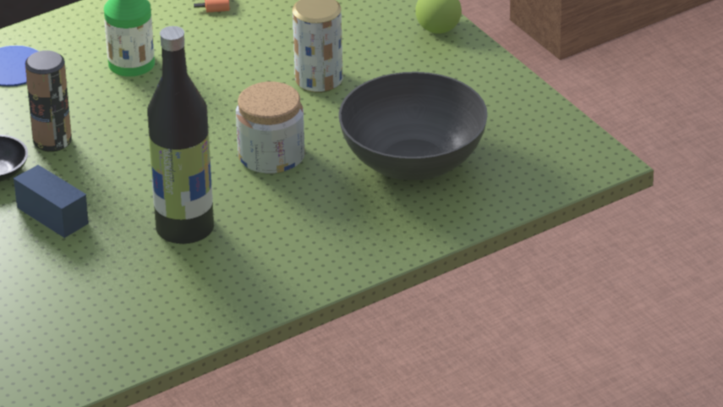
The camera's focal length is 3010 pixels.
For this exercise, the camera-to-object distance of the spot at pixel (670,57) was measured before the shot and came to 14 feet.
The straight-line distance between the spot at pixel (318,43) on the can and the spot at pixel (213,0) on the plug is 0.7 feet.
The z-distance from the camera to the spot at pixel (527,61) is 14 feet.
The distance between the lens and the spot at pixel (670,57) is 14 feet.
